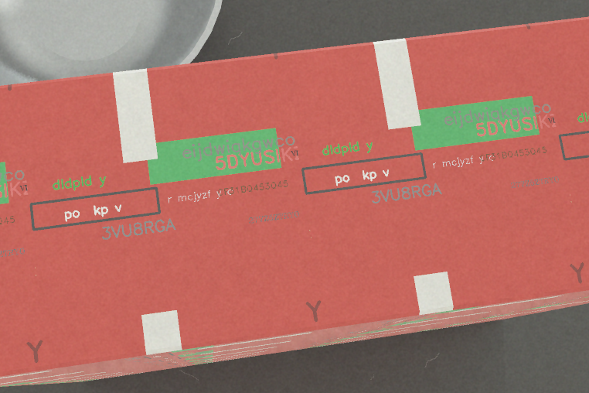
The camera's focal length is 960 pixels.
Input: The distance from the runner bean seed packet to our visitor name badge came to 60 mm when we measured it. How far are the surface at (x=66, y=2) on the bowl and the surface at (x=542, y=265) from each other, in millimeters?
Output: 349
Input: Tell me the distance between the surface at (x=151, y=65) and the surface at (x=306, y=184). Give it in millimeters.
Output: 293
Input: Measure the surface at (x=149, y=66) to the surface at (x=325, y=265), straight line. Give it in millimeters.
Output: 301
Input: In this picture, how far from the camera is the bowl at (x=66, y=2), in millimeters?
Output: 480
